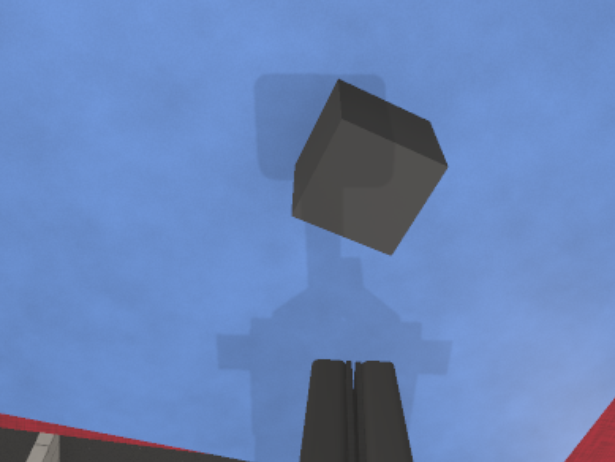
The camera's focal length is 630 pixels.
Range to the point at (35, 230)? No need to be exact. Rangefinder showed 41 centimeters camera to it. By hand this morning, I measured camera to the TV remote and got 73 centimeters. 41 centimeters.
